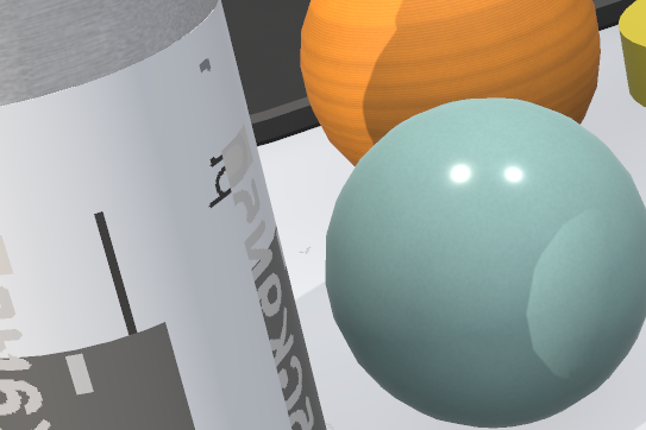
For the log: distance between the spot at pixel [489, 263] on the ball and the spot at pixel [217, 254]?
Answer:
Around 2.6 in.
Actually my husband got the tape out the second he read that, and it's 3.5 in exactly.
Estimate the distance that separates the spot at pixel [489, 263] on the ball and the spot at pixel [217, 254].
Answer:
3.5 in.
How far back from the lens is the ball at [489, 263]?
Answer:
Around 19.6 in.
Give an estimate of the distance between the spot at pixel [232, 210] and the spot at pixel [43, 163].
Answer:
Around 1.9 in.
